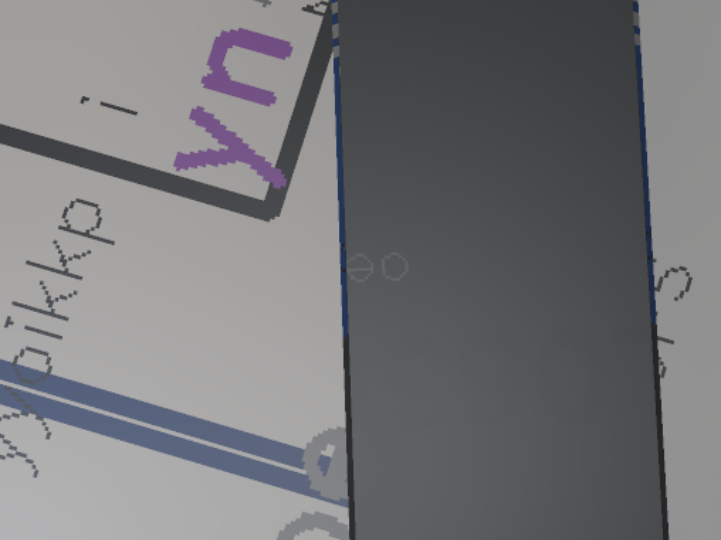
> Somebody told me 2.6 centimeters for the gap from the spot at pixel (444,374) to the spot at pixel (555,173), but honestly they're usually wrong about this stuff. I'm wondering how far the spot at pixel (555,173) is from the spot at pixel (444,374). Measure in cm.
2.9 centimeters.
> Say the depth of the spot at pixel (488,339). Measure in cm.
30.6 centimeters.
